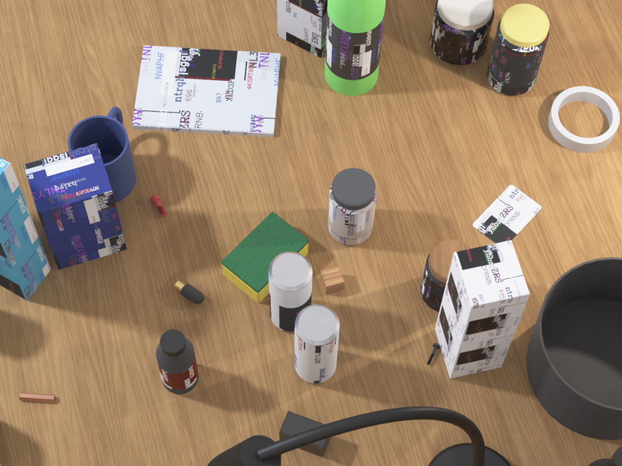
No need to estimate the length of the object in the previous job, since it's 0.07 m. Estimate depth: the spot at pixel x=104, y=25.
about 1.9 m
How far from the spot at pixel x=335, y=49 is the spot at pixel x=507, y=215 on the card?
about 0.32 m
